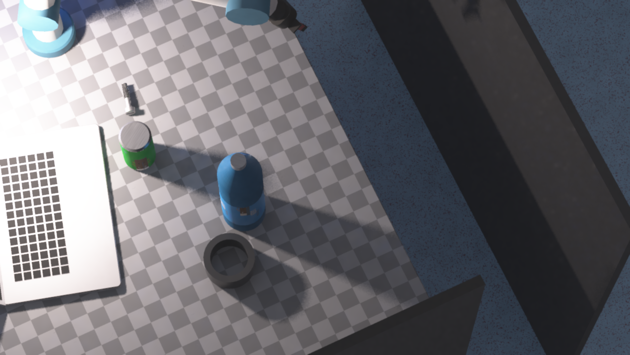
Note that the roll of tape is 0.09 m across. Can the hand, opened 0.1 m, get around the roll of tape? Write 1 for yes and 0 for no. 1
